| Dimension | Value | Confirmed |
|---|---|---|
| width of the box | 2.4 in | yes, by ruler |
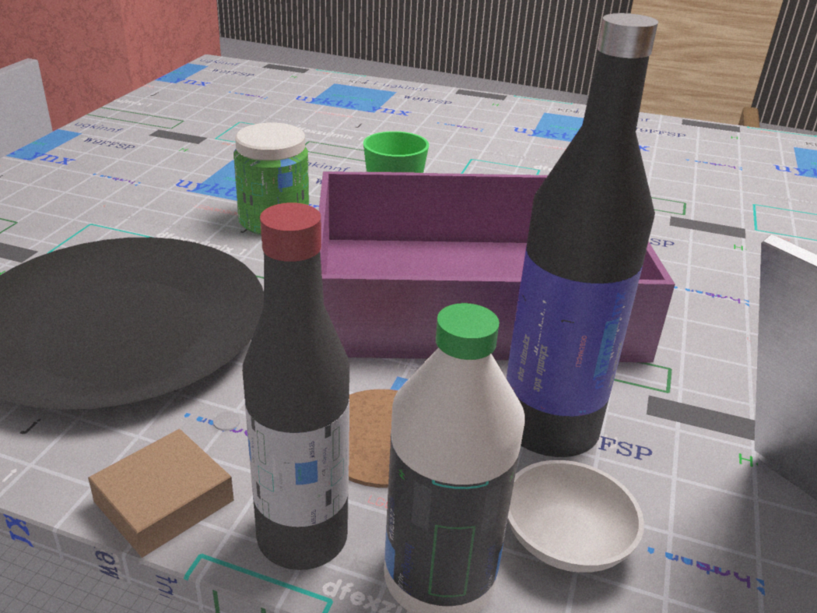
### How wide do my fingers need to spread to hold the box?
2.4 in

